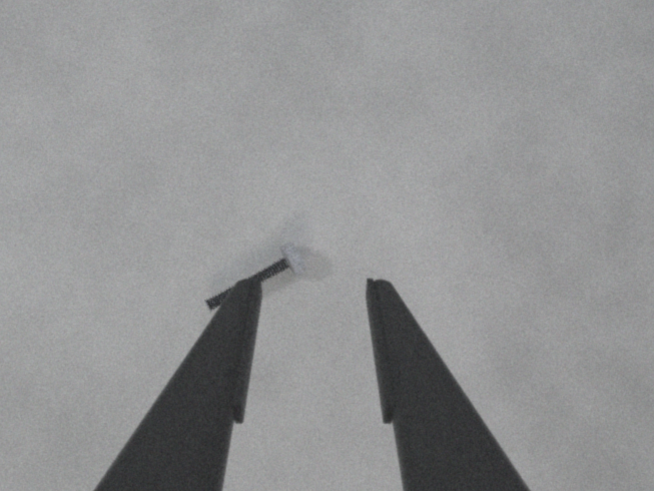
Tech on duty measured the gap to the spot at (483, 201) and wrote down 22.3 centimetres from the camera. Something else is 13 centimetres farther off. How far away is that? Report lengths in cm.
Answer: 35.3 centimetres
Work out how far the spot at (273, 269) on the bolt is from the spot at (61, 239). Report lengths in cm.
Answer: 8.8 centimetres
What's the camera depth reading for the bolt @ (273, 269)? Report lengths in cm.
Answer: 19.4 centimetres
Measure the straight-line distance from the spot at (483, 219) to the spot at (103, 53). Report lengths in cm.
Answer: 18.7 centimetres
